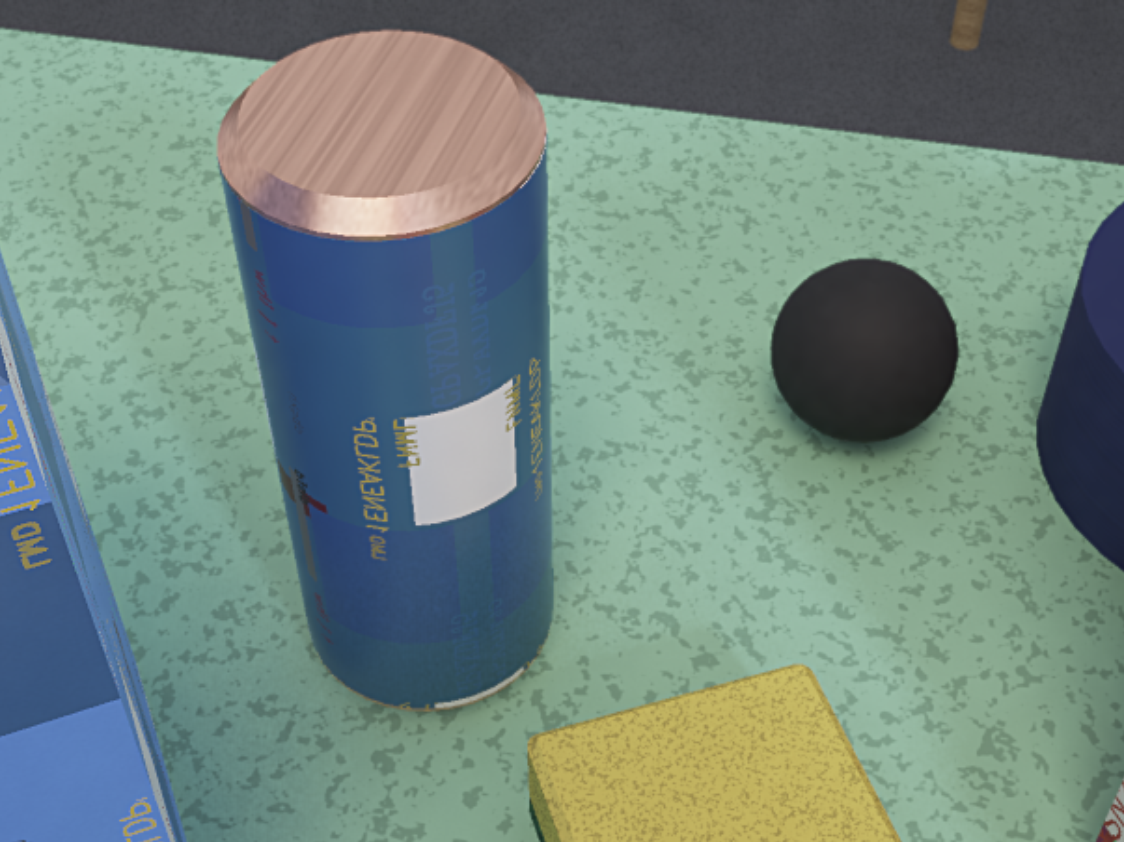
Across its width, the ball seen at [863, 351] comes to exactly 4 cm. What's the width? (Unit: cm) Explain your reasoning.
True size ≈ 4.0 cm, as given
There's nothing to calculate: the width is 4.0 cm.
